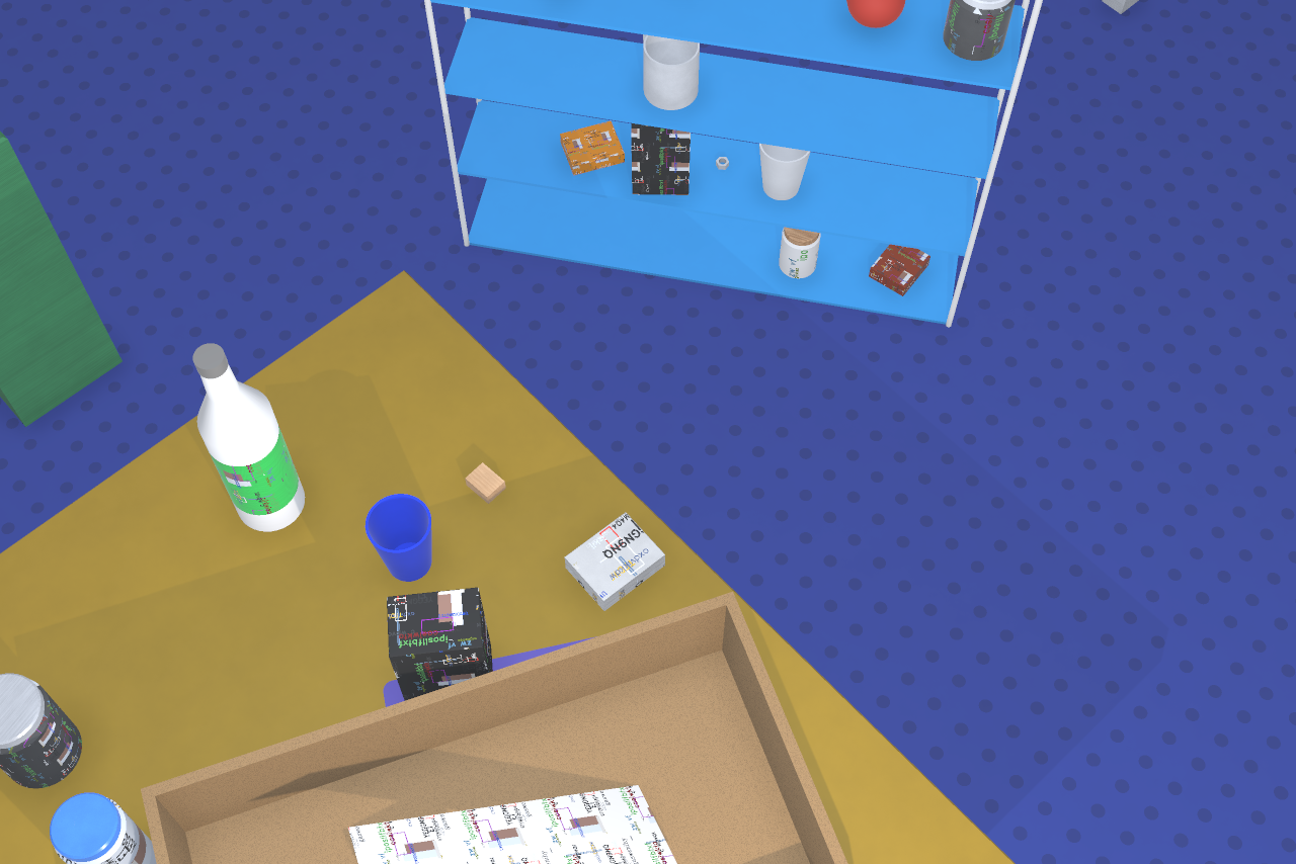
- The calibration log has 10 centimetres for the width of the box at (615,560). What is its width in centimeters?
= 10
